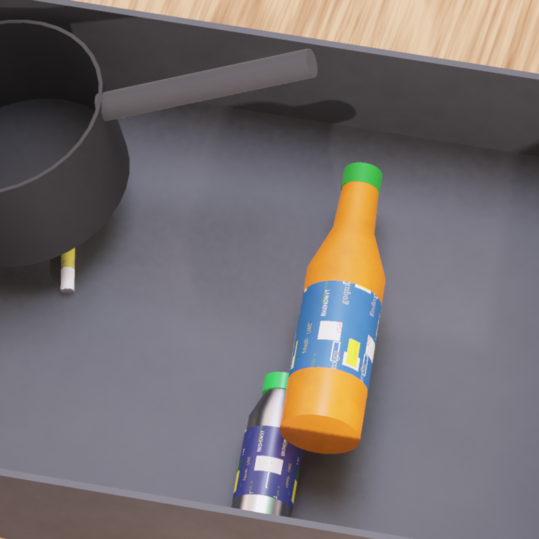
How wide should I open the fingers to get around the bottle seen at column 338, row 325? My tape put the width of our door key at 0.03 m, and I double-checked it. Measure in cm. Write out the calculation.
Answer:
Distance ~ 245.0 cm
Edge pixels: (302, 301), (379, 314)
Size in the image = sqrt((379 - 302)**2 + (314 - 301)**2) = 78 px
Focal length ~ 3270 px
True size = distance * size in the image / focal length = 245.0 * 78 / 3270 = 5.8 cm
